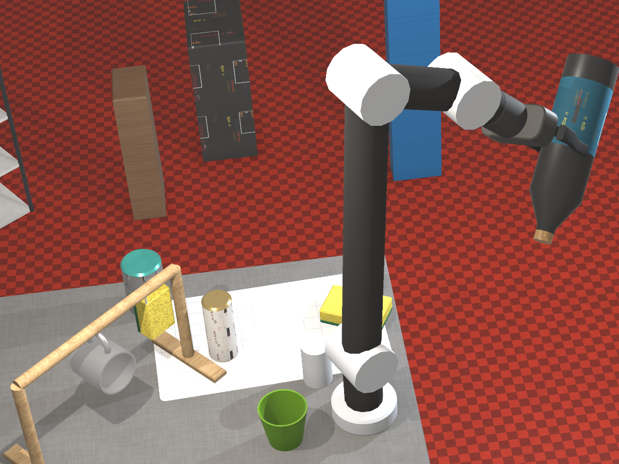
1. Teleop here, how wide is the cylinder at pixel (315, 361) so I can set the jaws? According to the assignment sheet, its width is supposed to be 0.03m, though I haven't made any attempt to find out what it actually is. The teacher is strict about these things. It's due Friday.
Approximately 0.05m.
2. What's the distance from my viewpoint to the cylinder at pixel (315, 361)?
Approximately 2.72m.
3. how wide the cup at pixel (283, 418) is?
Approximately 0.07m.
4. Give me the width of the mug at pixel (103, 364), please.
Approximately 0.1m.
